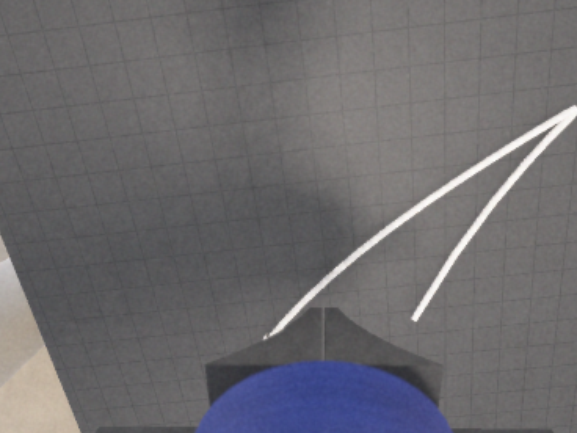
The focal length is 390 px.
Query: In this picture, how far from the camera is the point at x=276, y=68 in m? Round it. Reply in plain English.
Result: It's 0.2 metres away.
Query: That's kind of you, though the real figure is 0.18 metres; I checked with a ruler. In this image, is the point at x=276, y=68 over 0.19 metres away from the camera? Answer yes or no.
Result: no
